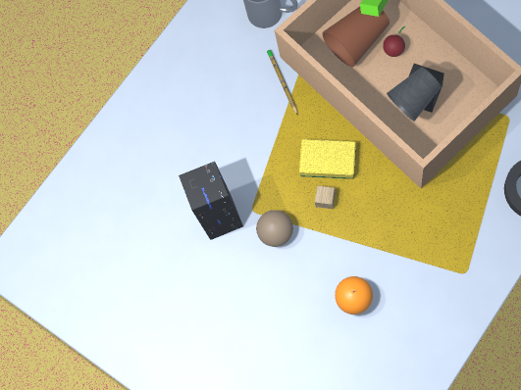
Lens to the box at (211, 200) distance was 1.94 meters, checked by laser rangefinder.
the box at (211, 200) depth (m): 1.94
